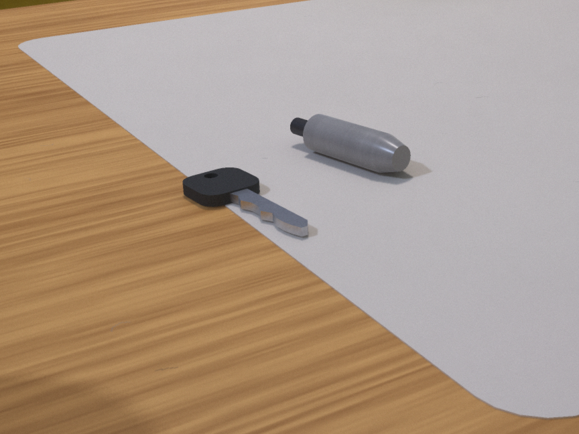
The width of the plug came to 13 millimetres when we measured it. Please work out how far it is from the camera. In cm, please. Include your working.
Physical size ≈ 1.3 cm, as given
Endpoints: (343, 161), (356, 124)
Apparent size = √((356 − 343)² + (161 − 124)²) = 39 px
Focal length ≈ 990 px
Distance = focal length × physical size ÷ apparent size = 990 × 1.3 ÷ 39 = 33.0 cm
